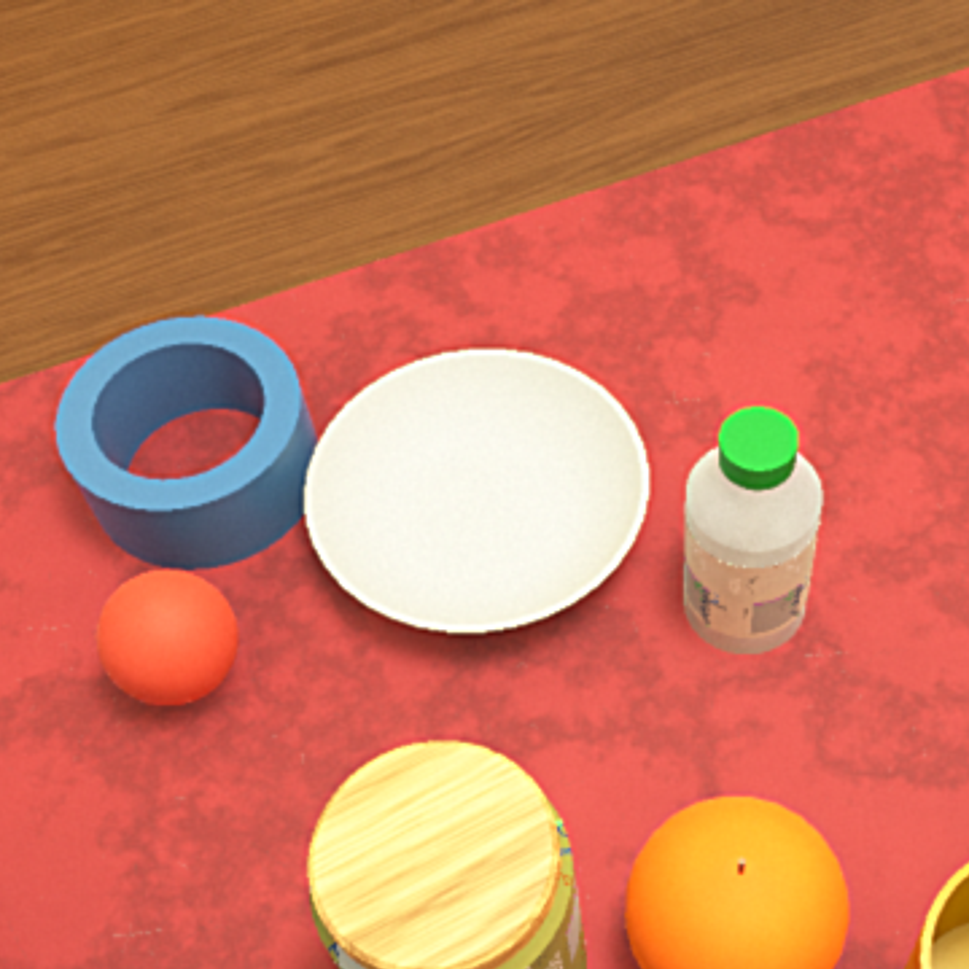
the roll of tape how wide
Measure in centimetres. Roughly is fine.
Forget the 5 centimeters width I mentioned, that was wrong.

The roll of tape has a width of 10 centimeters.

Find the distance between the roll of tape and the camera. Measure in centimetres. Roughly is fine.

The depth of the roll of tape is 71 centimeters.

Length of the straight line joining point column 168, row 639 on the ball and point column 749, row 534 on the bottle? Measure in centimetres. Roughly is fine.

As the crow flies, point column 168, row 639 on the ball to point column 749, row 534 on the bottle is 24 centimeters.

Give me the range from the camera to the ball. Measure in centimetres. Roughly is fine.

Along the camera's viewing axis, the ball is 61 centimeters out.

